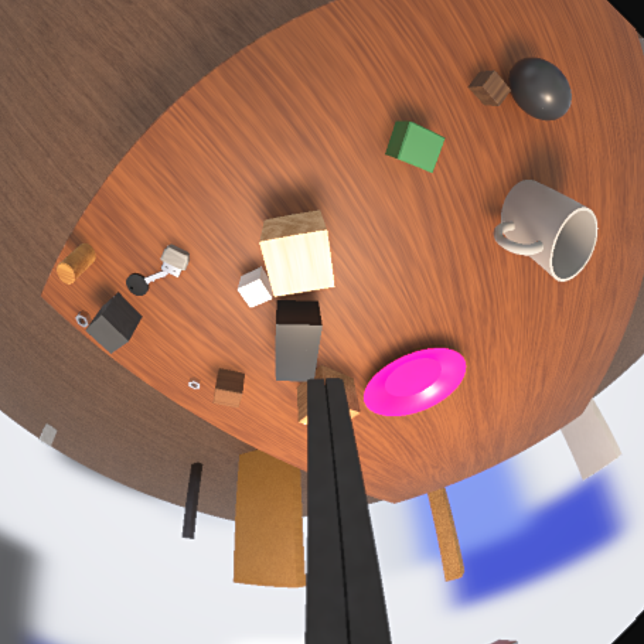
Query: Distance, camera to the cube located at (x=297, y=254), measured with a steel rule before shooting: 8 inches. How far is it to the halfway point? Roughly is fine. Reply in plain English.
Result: It works out to 4 inches.
